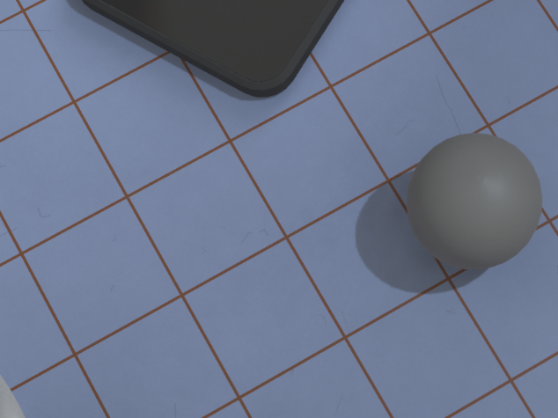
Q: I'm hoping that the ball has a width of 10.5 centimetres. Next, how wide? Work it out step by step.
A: Distance from the camera ≈ 25.6 cm
Edges: (426, 249), (522, 153)
Size in pixels = √((522 - 426)² + (249 - 153)²) = 136 px
Focal length ≈ 950 px
Actual size = distance from the camera · size in pixels / focal length = 25.6 · 136 / 950 = 3.7 cm
